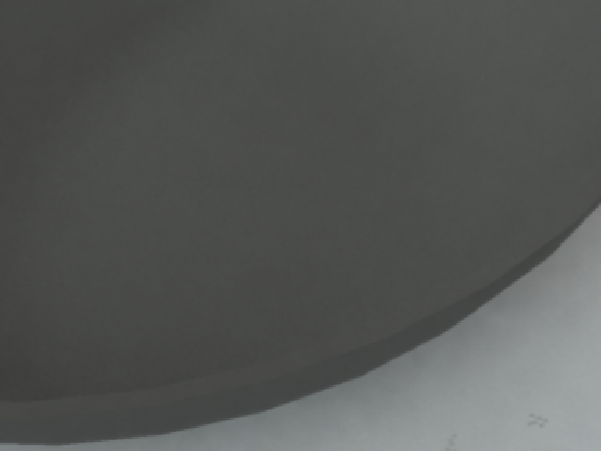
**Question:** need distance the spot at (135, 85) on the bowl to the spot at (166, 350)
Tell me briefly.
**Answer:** Looks like 6.6 cm.

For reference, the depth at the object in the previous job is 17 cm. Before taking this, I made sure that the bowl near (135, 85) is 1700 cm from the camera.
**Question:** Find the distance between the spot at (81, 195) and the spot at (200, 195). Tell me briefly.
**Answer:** It's about 1.9 cm.

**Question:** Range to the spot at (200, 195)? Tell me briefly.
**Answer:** About 33.7 cm.

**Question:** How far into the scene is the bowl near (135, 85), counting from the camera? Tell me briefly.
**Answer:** Roughly 36.2 cm. The 1700 cm figure must have the wrong number or unit.

